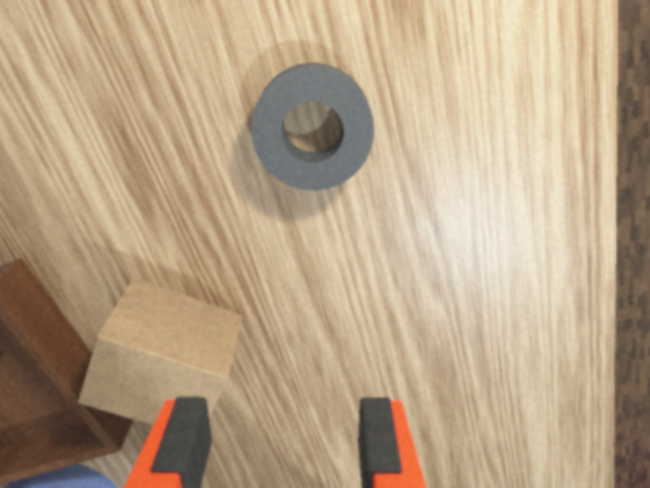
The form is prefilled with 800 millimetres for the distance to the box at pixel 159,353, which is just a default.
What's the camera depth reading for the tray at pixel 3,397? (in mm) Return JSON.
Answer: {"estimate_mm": 363}
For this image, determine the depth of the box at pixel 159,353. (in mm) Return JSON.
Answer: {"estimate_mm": 275}
